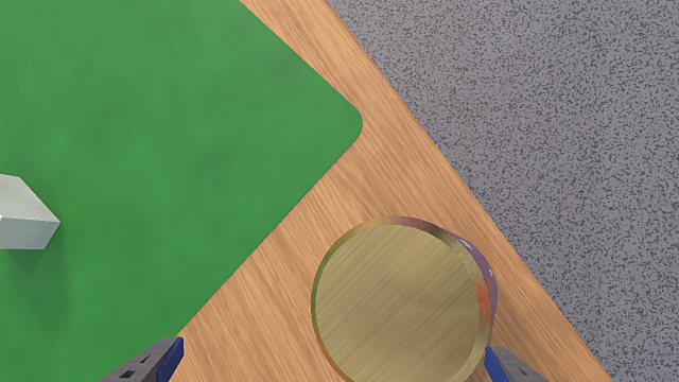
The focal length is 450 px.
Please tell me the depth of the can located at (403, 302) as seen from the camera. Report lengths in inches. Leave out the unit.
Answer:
7
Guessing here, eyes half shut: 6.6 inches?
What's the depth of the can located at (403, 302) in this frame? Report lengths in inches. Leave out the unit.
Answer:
7
